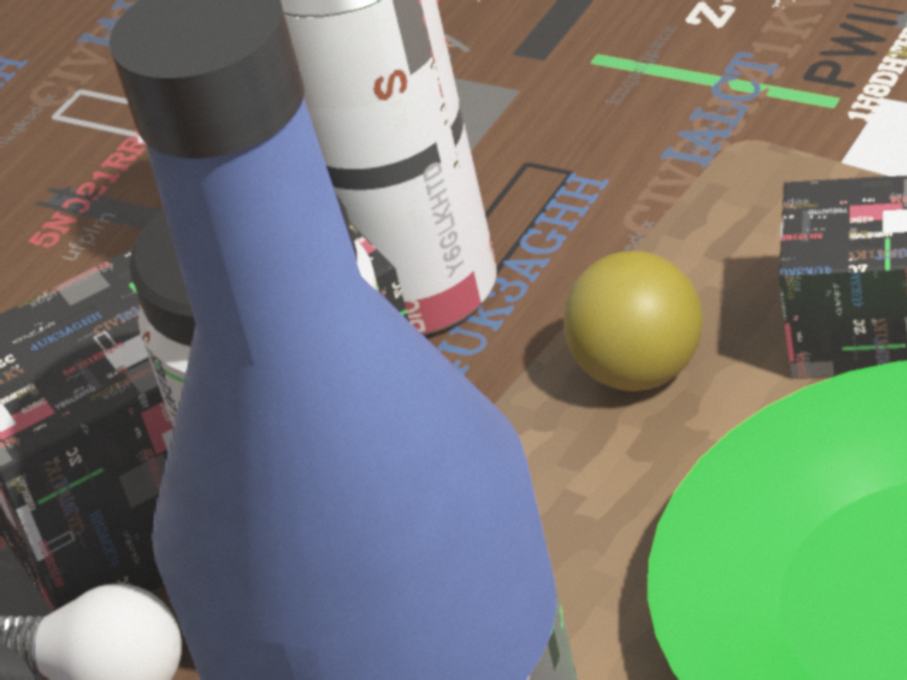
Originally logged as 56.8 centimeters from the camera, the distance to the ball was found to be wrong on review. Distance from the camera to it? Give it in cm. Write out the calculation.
True size ≈ 4.2 cm
Edge pixels: (584, 370), (681, 272)
Apparent size = √((681 - 584)² + (370 - 272)²) = 138 px
Focal length ≈ 2580 px
Depth = focal length · true size / apparent size = 2580 · 4.2 / 138 = 78.5 cm
